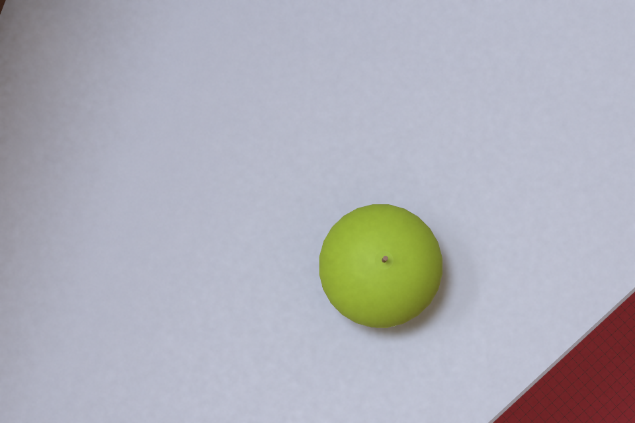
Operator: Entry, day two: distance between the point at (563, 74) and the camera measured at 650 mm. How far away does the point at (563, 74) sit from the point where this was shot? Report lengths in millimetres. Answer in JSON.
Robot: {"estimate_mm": 650}
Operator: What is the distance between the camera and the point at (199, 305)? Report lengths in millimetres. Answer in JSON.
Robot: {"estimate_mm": 630}
